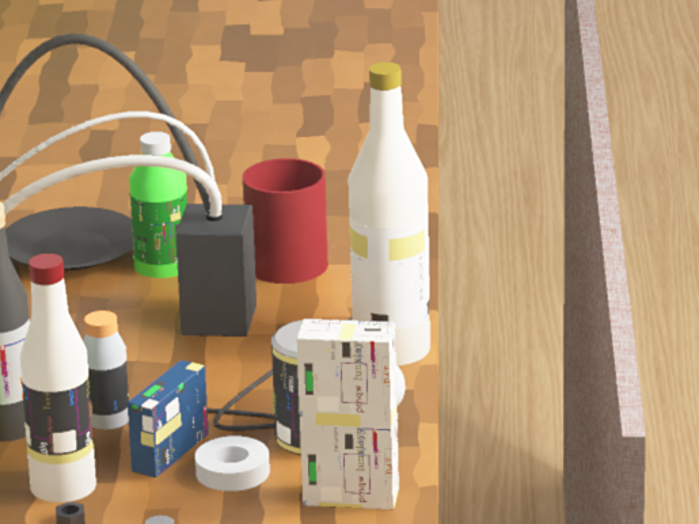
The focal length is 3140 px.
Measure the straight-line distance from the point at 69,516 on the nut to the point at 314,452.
0.7 ft
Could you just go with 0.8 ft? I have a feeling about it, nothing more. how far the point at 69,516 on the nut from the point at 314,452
0.7 ft
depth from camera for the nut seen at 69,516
9.3 ft
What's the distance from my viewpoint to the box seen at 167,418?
9.5 ft
